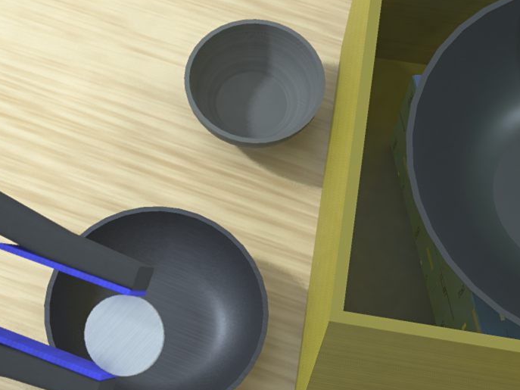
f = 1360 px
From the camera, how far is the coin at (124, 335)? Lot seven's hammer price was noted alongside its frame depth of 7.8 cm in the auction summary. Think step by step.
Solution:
Real size ≈ 2.4 cm
Edges: (85, 335), (163, 335)
Size in pixels = 163 - 85 = 78 px
Depth = focal length · real size / size in pixels = 1360 · 2.4 / 78 = 41.8 cm
